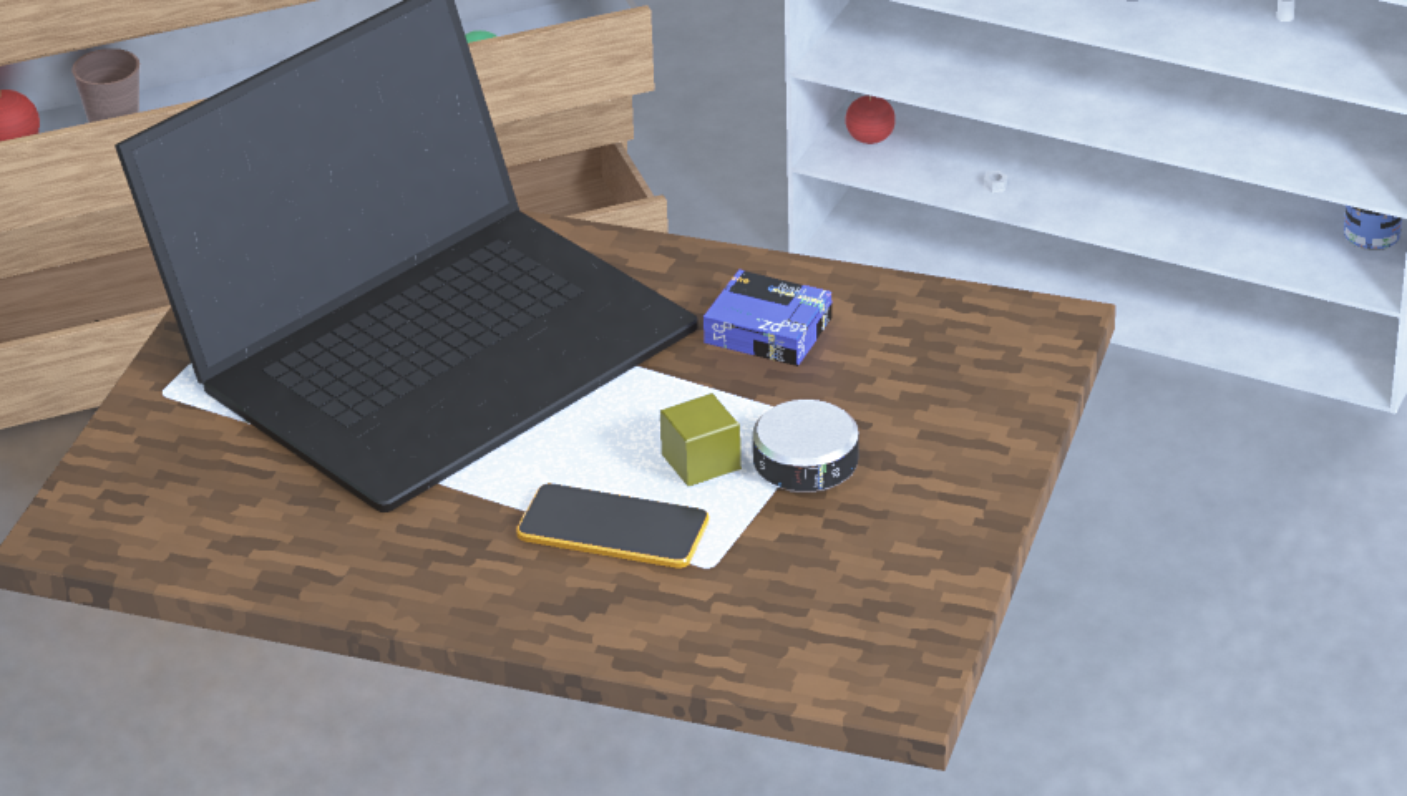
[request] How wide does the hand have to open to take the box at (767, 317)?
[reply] roughly 0.09 metres
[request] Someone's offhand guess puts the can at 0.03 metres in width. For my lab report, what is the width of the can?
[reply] roughly 0.08 metres
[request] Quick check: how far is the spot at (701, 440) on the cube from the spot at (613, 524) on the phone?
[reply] roughly 0.1 metres
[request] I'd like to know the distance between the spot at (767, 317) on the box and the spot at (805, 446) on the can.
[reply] roughly 0.19 metres
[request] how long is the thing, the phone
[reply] roughly 0.14 metres
